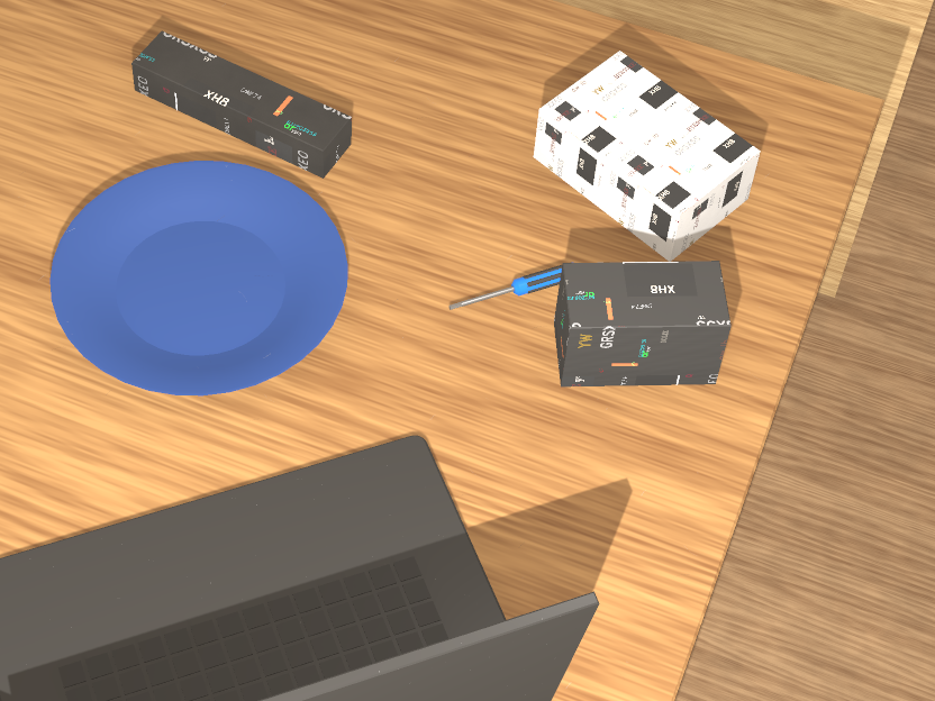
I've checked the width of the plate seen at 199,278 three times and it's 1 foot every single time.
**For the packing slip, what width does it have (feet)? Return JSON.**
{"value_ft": 1}

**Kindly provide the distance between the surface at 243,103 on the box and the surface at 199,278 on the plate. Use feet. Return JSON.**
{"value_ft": 0.7}

